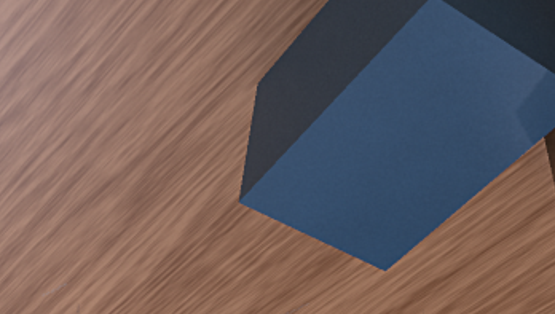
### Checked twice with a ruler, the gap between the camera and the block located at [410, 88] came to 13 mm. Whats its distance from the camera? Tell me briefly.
Roughly 13 centimetres. The 13 mm figure must have the wrong number or unit.

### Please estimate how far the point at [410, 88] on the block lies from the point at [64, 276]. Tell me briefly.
Straight line: 12 centimetres.

